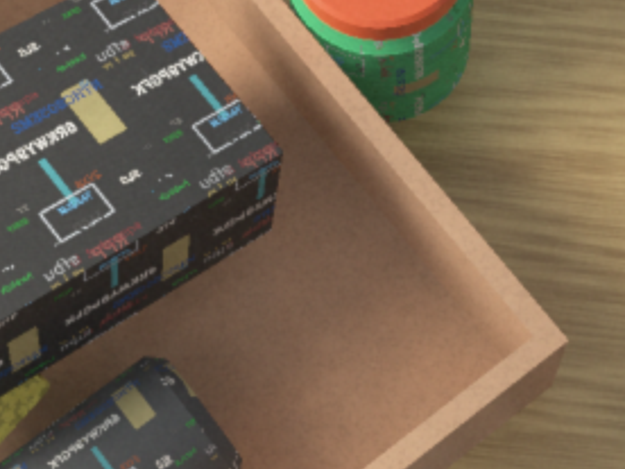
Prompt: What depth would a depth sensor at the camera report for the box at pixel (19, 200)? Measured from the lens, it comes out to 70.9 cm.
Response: 70.9 cm

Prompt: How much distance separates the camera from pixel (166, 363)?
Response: 77.1 cm

